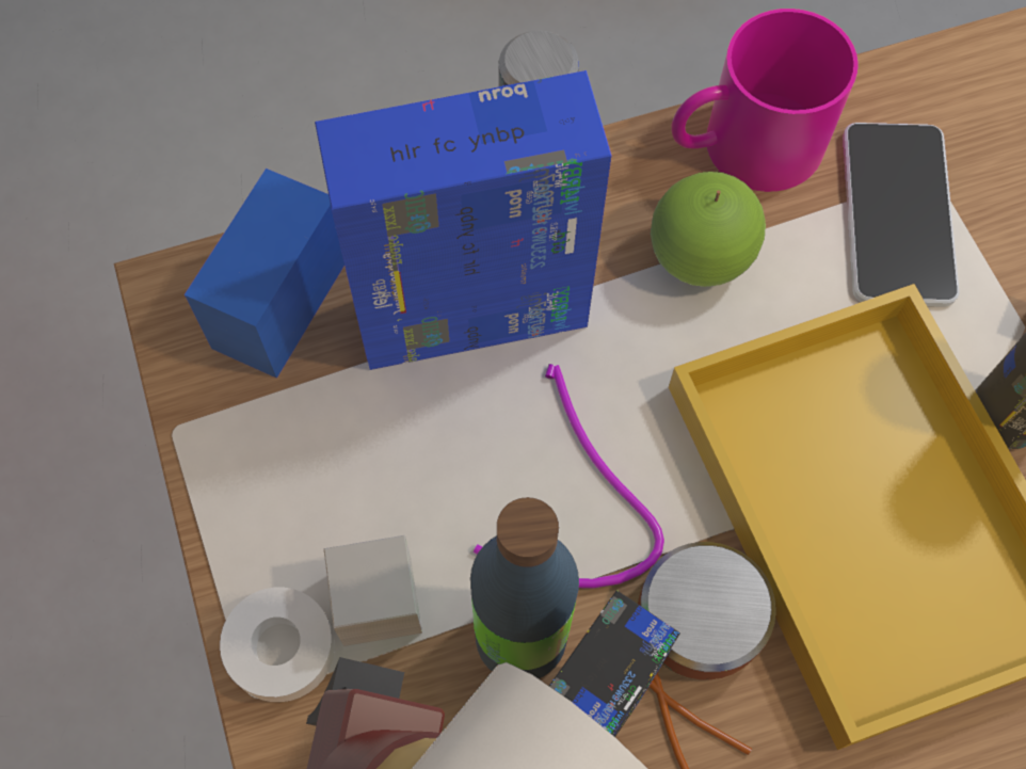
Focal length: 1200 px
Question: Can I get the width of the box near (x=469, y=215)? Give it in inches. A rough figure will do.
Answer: Approximately 6 in.

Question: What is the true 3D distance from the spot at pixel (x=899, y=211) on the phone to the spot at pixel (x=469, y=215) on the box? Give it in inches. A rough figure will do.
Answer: It's about 14 in.

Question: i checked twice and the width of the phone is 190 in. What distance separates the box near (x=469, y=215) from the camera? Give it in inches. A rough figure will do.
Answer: I'd say 28 in.

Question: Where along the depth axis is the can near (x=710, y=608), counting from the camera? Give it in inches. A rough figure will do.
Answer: The camera is 30 in from the can near (x=710, y=608).

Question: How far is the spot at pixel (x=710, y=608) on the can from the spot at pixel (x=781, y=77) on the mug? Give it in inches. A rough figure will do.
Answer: Around 17 in, point to point.

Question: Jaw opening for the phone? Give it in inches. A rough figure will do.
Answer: It looks closer to 3 in, so I'd double-check that 190 in.

